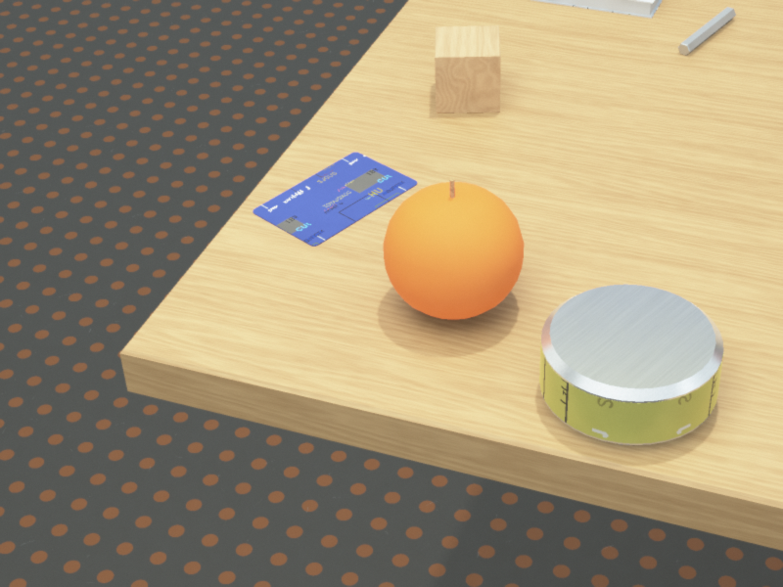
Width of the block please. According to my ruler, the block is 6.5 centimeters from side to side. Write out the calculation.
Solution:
Actual size = 6.5 cm (as stated)
Answer: 6.5 cm
